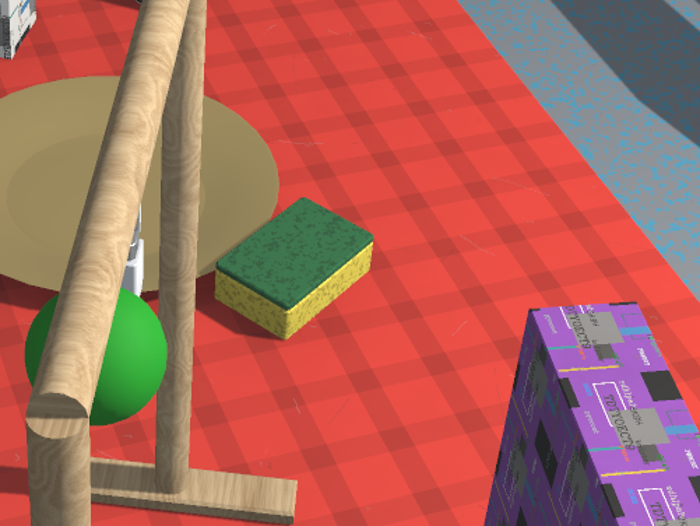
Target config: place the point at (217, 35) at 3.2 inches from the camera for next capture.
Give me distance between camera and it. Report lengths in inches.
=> 58.6
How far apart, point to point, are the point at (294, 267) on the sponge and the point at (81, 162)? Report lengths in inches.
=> 8.8
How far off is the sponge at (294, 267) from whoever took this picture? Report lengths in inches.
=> 47.8
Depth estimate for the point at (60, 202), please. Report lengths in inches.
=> 50.9
